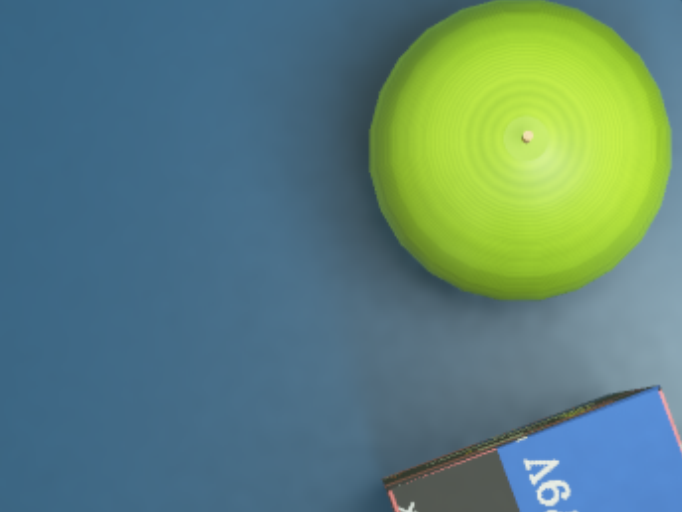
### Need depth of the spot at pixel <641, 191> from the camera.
In camera coordinates, the spot at pixel <641, 191> has a depth of 94.2 centimetres.

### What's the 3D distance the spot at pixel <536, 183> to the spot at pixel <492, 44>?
Straight-line distance, the spot at pixel <536, 183> to the spot at pixel <492, 44>: 3.9 centimetres.

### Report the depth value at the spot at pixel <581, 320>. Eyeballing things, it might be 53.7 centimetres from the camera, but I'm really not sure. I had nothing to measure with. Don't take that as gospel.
The spot at pixel <581, 320> sits 100.1 centimetres from the camera.

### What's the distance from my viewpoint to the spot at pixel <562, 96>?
Seen from the camera, the spot at pixel <562, 96> lies at a depth of 93 centimetres.

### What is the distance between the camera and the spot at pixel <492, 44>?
The camera depth at the spot at pixel <492, 44> is 93.7 centimetres.

